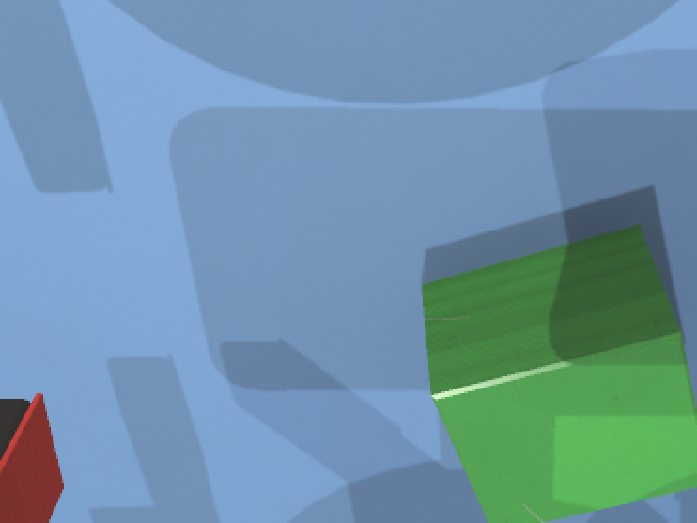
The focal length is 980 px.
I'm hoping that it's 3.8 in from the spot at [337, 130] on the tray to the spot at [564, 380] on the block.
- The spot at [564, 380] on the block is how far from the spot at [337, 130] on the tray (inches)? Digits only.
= 1.6
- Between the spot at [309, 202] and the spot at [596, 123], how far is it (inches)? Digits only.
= 1.5
